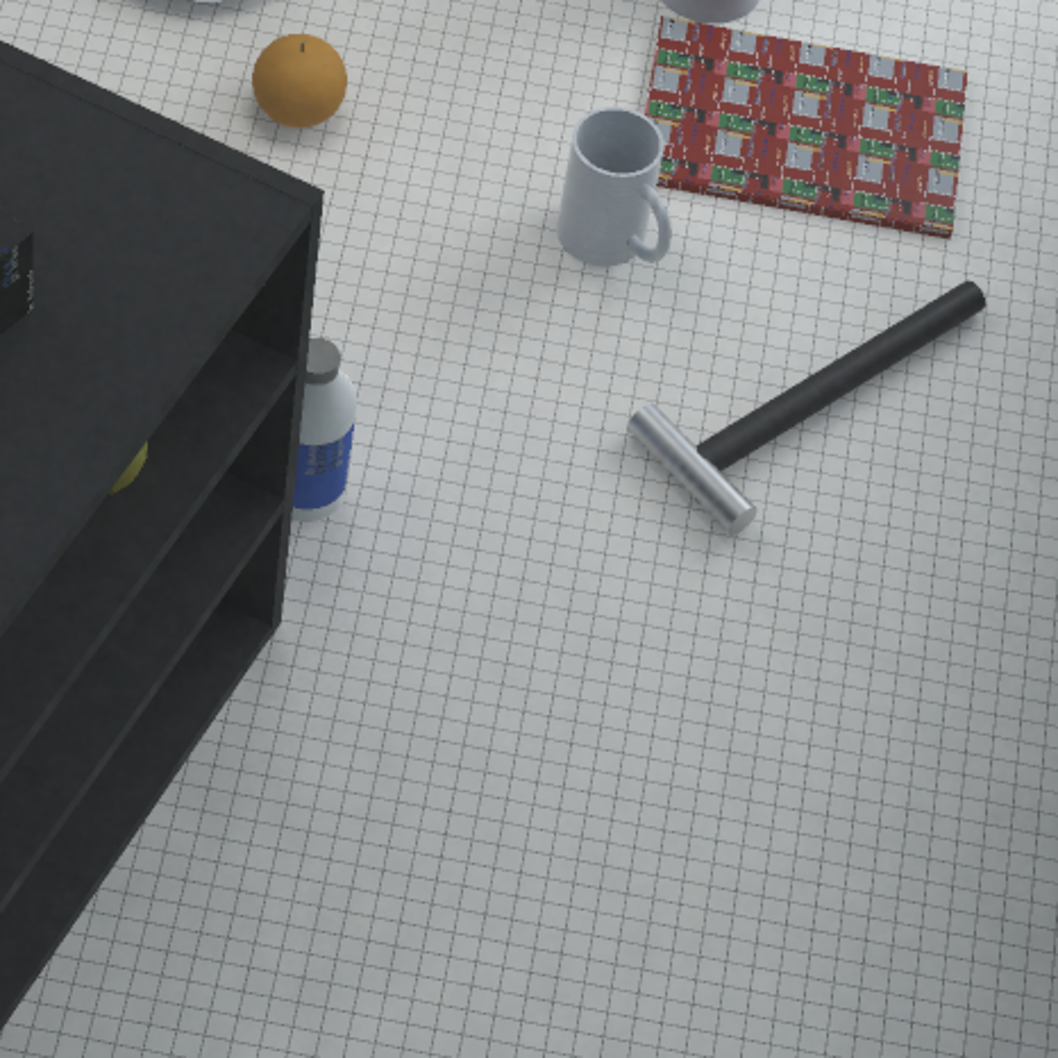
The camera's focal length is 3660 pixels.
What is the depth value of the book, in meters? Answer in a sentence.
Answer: The distance from the camera to the book is 2.79 meters.
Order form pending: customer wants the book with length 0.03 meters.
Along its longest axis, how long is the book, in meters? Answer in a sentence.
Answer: The true length of the book, not its pixel size, is 0.24 meters.
